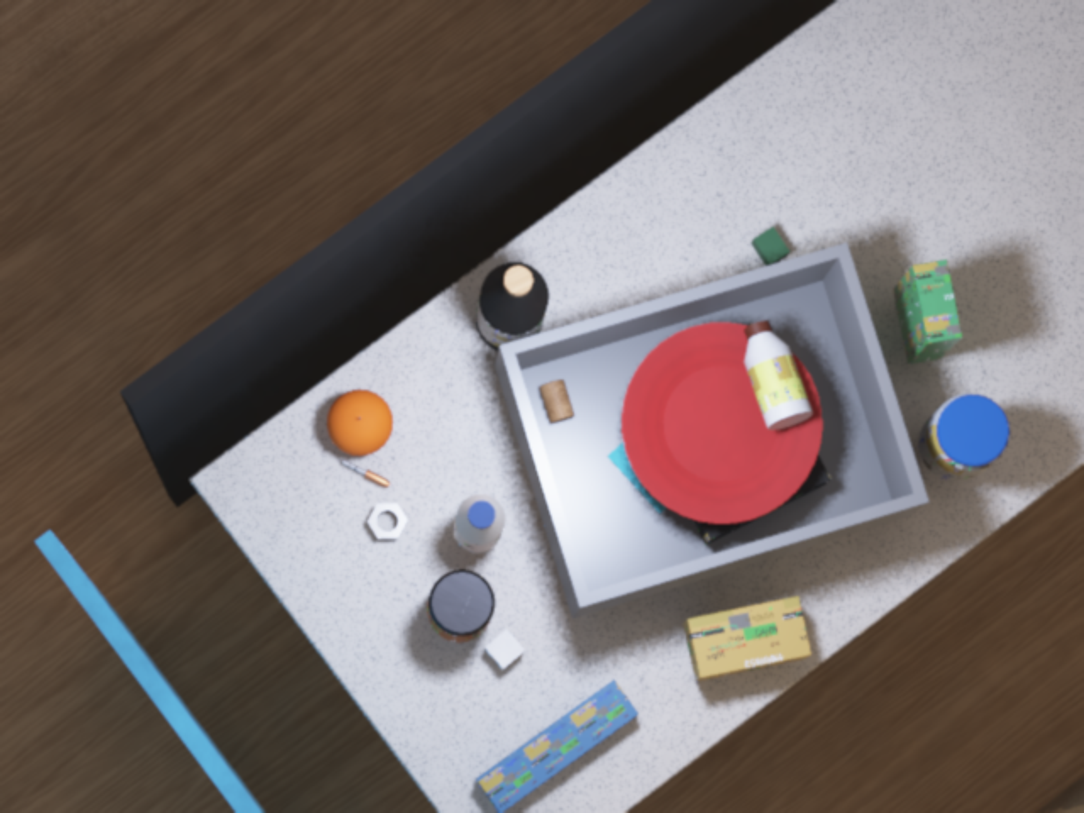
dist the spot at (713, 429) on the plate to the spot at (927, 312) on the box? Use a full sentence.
Going straight from the spot at (713, 429) on the plate to the spot at (927, 312) on the box covers 27 cm.

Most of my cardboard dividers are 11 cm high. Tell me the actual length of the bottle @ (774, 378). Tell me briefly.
Along its longest axis, the bottle @ (774, 378) measures 12 cm.

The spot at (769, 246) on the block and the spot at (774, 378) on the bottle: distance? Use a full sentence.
From the spot at (769, 246) on the block to the spot at (774, 378) on the bottle it is 21 cm.

